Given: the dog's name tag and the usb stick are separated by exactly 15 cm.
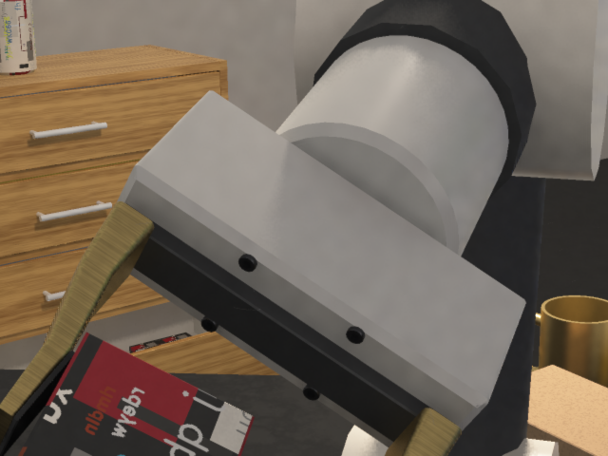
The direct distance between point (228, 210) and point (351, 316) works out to 4 cm.
